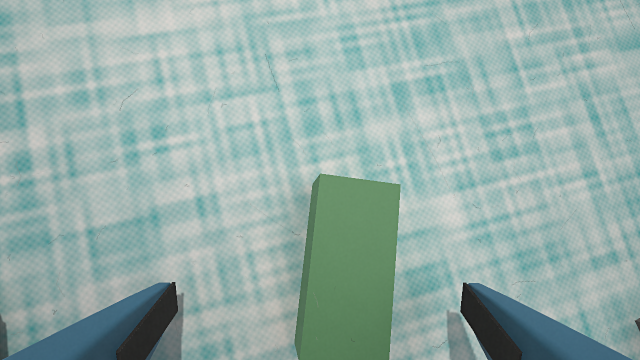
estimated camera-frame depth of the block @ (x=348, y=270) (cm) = 10
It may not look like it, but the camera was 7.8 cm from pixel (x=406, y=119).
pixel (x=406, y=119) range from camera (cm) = 7.8
